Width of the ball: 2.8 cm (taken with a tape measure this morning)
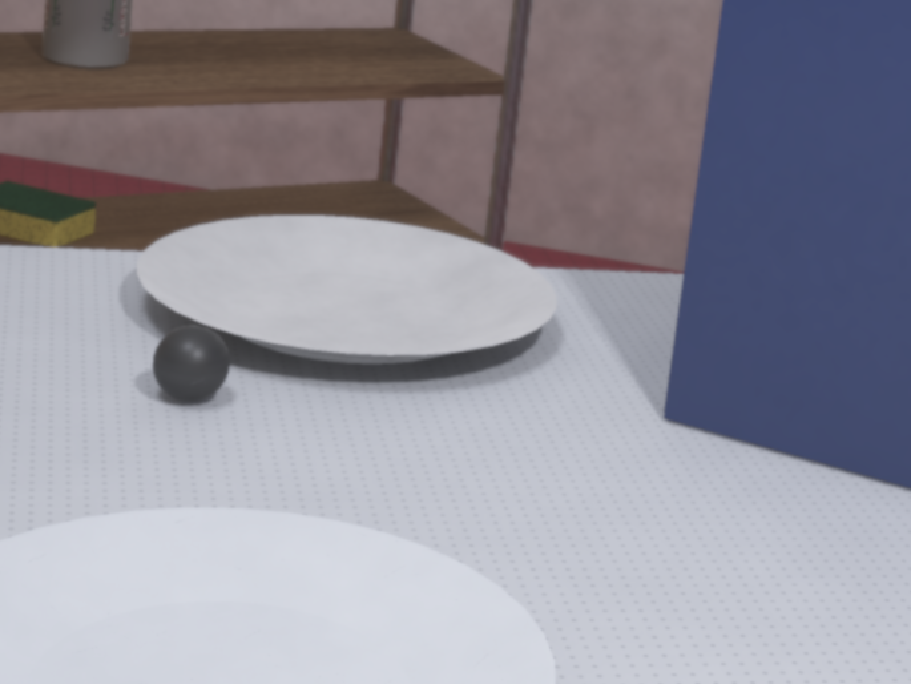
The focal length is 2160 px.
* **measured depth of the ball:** 81.6 cm
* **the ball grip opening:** 2.8 cm
